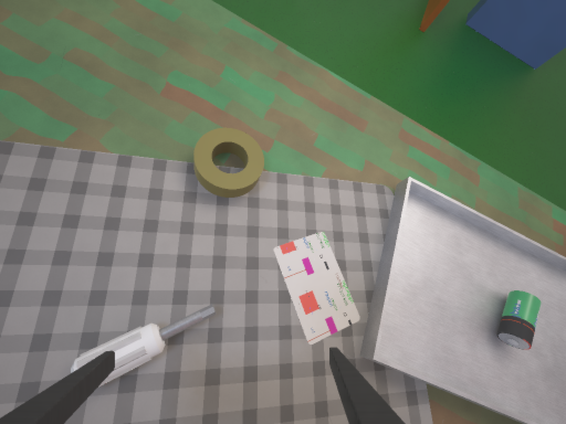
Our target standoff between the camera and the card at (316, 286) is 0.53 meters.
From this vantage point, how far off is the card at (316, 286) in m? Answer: 0.248
